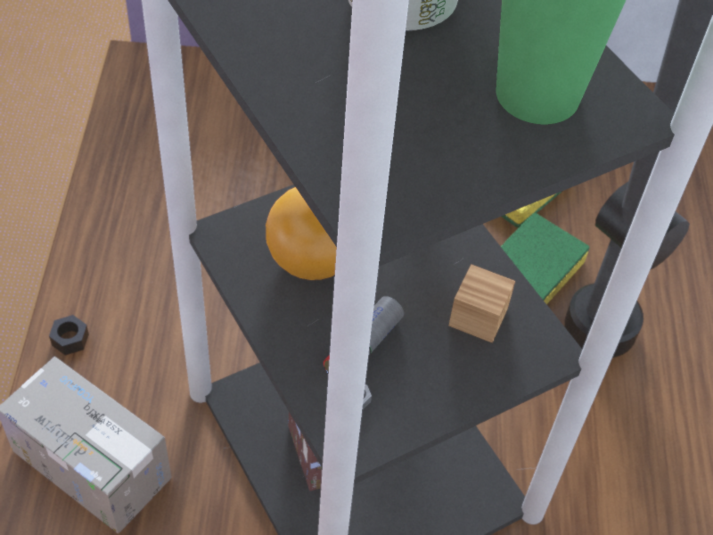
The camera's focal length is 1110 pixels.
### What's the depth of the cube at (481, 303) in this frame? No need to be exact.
0.79 metres.

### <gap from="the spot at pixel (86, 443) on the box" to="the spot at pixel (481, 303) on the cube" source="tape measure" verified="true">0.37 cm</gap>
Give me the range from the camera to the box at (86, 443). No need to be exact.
0.93 metres.

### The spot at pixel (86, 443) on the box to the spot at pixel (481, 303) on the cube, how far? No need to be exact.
About 0.37 metres, going by the photo. Is 0.37 cm a typo?

